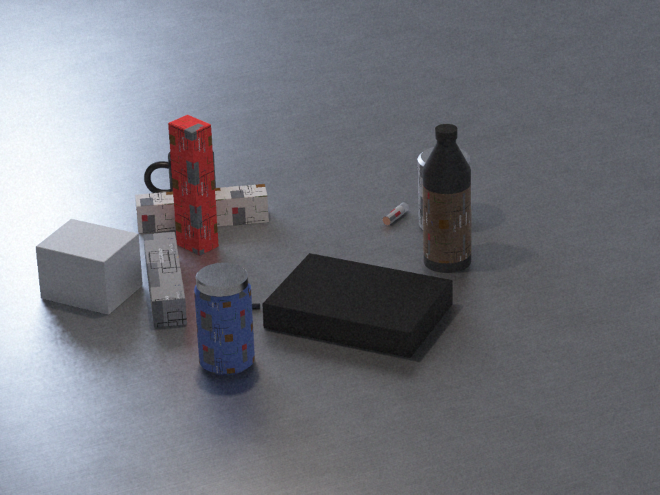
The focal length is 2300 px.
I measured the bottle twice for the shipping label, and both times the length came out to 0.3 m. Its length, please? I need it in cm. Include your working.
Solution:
True size = 30.0 cm (as stated)
No estimate is needed, so the answer is 30.0 cm.
